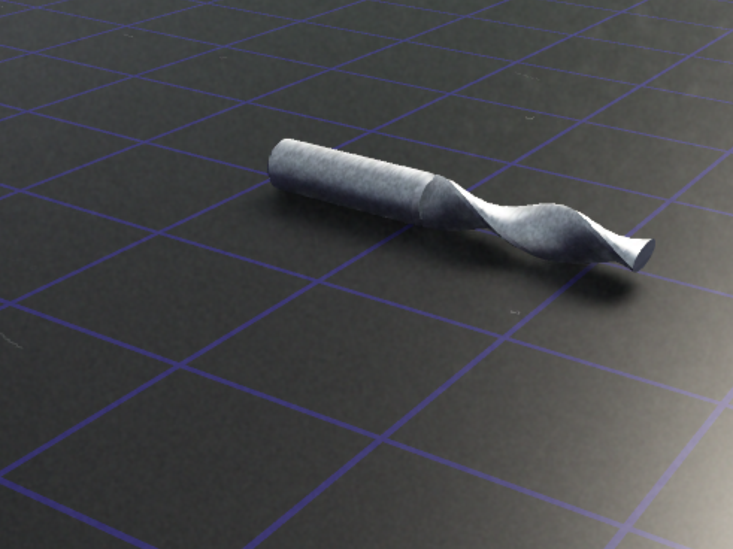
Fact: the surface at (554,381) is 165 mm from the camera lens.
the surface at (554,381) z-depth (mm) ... 165
